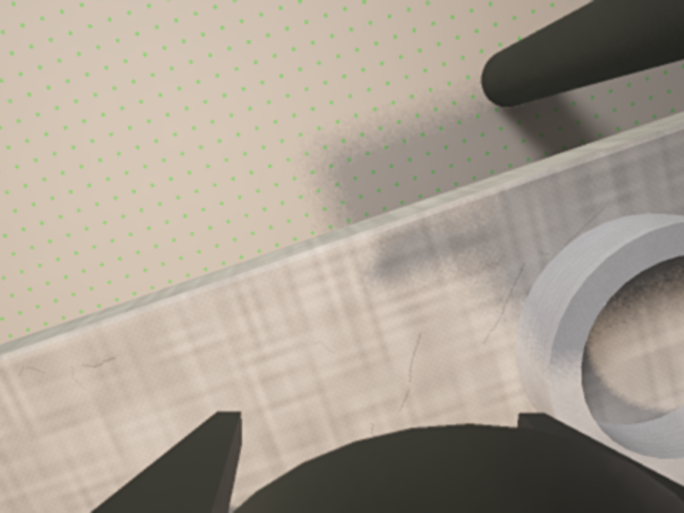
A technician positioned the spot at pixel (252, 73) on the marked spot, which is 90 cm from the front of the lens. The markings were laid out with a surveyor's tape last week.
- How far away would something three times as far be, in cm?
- That comes to 270 cm.
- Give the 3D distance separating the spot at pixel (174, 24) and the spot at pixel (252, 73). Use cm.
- It comes to 16.4 cm.
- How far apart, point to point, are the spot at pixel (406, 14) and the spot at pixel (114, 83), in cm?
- Straight line: 56 cm.
